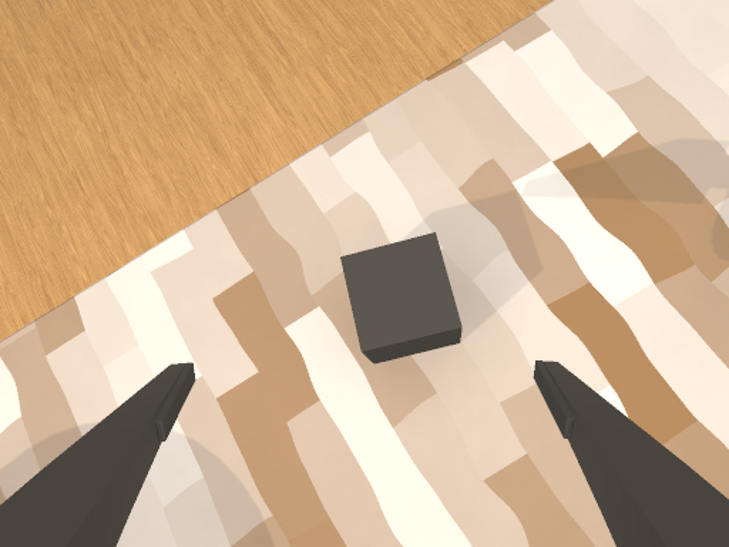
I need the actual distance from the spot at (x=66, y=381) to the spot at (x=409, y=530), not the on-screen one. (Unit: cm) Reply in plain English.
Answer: The 3D distance between the spot at (x=66, y=381) and the spot at (x=409, y=530) comes to 17.2cm.
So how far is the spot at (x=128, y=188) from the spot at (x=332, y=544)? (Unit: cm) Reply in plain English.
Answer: A straight line from the spot at (x=128, y=188) to the spot at (x=332, y=544) would be 125.1cm long.
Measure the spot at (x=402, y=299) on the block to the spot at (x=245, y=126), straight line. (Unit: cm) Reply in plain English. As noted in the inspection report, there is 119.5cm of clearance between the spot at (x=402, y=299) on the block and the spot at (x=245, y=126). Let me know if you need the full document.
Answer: Measured point to point, the spot at (x=402, y=299) on the block and the spot at (x=245, y=126) are 119.5cm apart.
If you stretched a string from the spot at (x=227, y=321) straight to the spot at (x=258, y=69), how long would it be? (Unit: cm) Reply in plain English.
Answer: The straight-line distance between the spot at (x=227, y=321) and the spot at (x=258, y=69) is 122.4cm.
